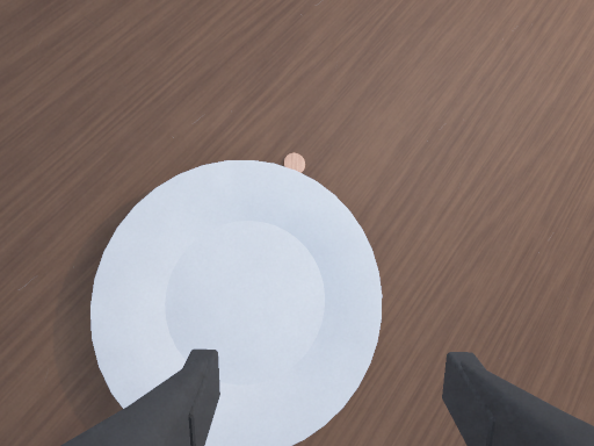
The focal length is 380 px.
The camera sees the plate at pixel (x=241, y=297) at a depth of 31.6 centimetres.
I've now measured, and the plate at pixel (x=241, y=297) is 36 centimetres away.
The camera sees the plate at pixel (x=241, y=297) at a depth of 36 centimetres.
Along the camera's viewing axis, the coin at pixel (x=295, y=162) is 39.8 centimetres out.
